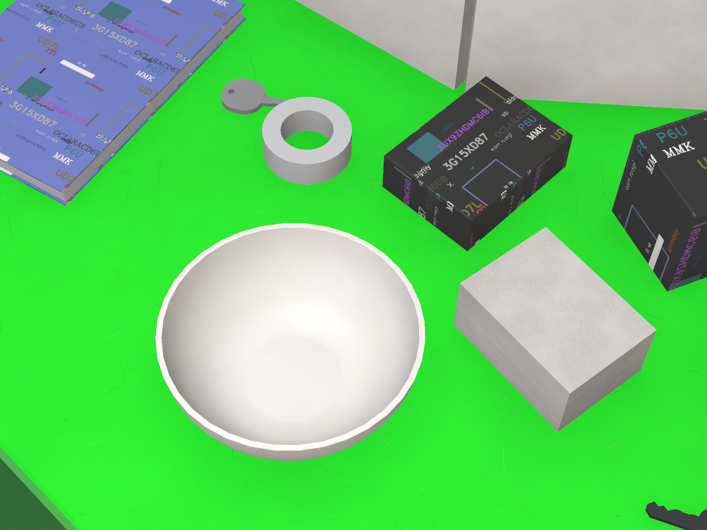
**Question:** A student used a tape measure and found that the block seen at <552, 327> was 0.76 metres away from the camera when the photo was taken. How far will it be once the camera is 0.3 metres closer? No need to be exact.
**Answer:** 0.46 metres

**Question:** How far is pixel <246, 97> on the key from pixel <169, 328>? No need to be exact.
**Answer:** 0.24 metres

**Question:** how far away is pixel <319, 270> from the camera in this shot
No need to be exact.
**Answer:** 0.8 metres

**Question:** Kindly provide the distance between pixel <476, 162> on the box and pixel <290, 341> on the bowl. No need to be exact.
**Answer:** 0.18 metres

